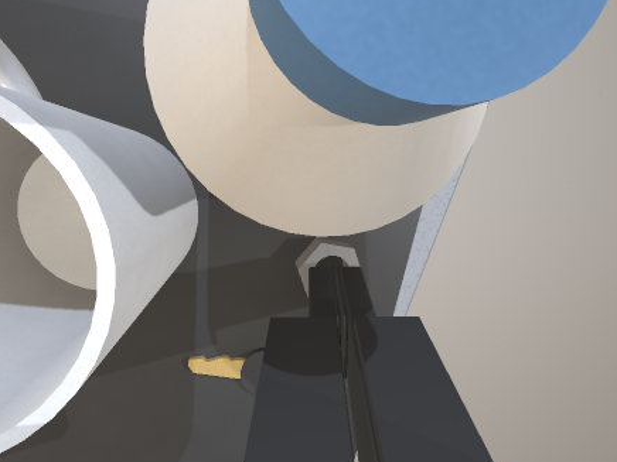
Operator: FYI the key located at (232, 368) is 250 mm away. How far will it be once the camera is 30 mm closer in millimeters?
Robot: 220
